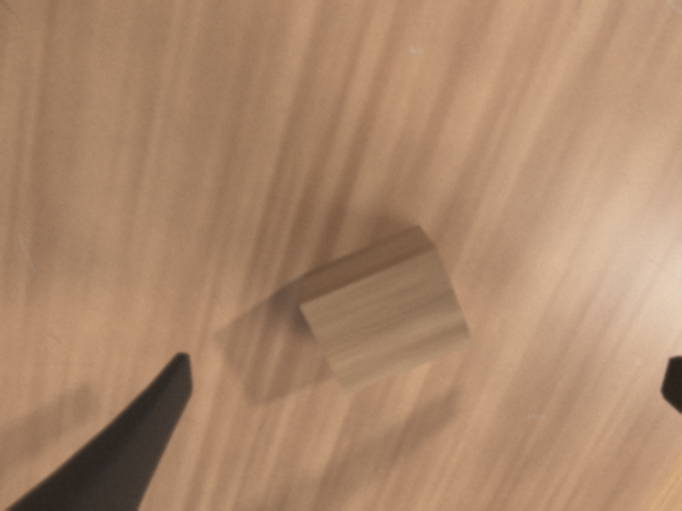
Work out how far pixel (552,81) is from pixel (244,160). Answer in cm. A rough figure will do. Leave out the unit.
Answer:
7
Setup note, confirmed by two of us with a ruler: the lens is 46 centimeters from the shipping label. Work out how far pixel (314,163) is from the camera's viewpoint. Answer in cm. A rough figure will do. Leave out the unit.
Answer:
11
